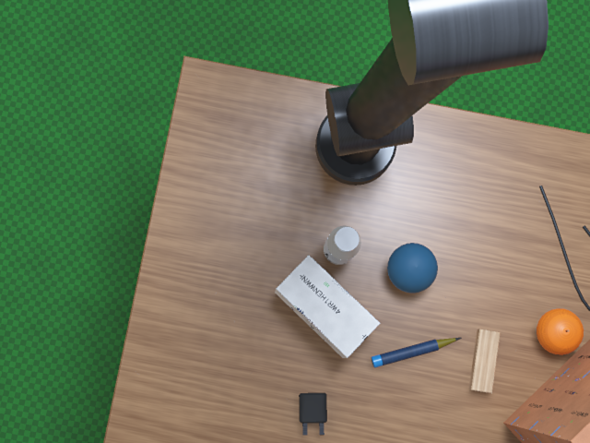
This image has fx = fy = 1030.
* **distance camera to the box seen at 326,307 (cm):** 131
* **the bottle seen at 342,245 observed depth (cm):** 128
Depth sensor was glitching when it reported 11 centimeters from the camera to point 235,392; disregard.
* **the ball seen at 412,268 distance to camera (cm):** 133
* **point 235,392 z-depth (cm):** 137
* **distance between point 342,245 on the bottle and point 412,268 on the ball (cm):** 11
